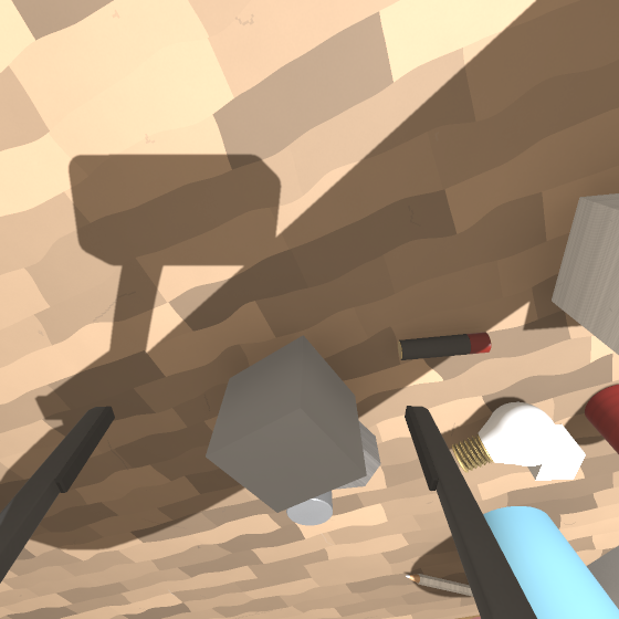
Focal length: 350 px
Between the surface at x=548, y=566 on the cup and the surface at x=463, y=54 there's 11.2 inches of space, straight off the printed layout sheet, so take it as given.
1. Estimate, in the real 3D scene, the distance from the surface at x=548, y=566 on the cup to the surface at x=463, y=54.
11.2 inches
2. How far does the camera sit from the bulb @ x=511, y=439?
7.3 inches
